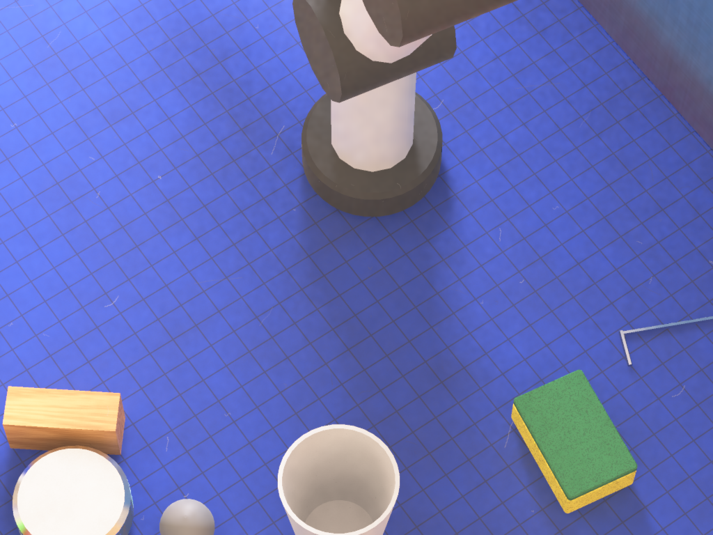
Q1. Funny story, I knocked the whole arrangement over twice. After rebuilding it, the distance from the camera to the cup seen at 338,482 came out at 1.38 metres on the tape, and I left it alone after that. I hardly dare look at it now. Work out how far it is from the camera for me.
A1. 1.38 metres.

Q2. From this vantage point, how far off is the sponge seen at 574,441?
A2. 1.39 metres.

